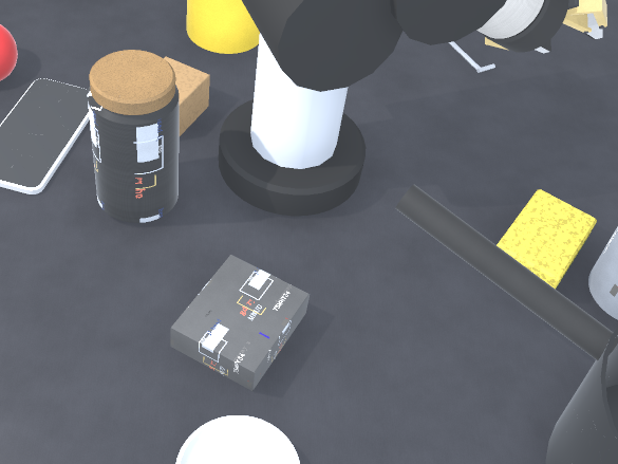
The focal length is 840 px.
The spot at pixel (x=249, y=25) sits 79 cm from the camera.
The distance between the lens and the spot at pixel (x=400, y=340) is 60.7 cm.
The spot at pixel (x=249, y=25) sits 79 cm from the camera.
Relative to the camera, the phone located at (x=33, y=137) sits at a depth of 68.7 cm.
